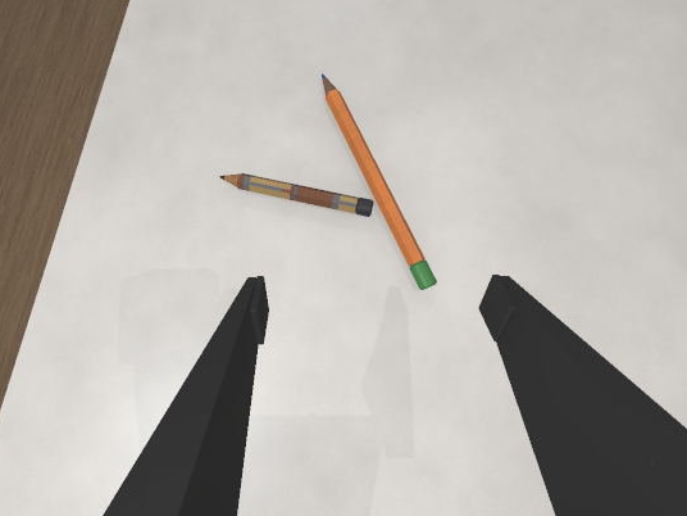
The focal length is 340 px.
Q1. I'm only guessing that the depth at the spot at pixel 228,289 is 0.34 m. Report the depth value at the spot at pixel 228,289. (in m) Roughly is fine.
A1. Roughly 0.18 m.

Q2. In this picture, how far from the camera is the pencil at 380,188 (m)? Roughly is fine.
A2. Maybe 0.18 m.

